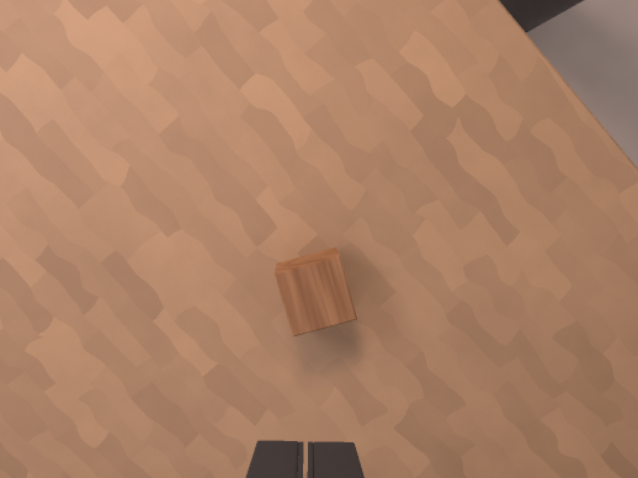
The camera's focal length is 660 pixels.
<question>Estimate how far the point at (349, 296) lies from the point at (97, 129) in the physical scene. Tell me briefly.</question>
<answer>~20.2 centimeters</answer>
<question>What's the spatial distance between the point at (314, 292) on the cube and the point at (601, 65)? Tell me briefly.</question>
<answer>Approximately 82.6 centimeters.</answer>
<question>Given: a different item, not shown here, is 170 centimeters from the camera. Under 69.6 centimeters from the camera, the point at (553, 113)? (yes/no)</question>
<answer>Yes</answer>
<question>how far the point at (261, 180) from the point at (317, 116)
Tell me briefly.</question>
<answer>Roughly 5.7 centimeters.</answer>
